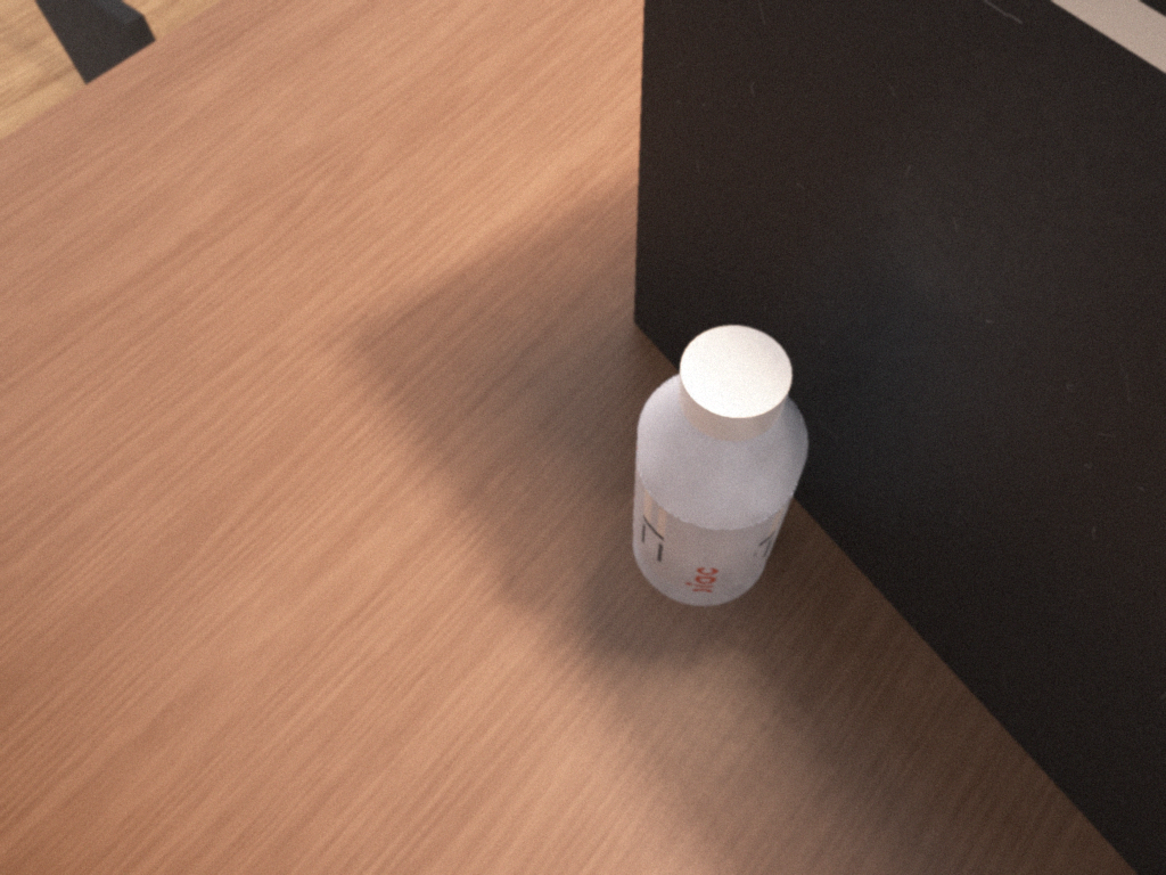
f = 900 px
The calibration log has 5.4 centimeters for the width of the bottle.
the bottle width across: 5.4 centimeters
